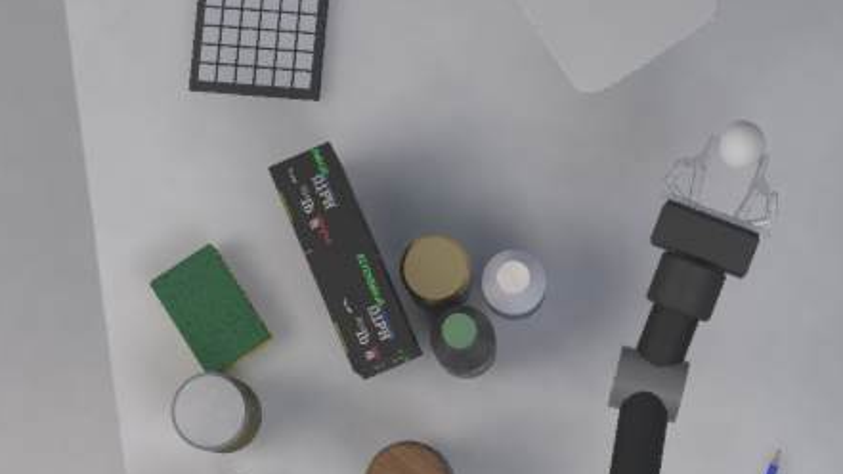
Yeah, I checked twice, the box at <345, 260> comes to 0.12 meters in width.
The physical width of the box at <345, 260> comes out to 0.12 meters.
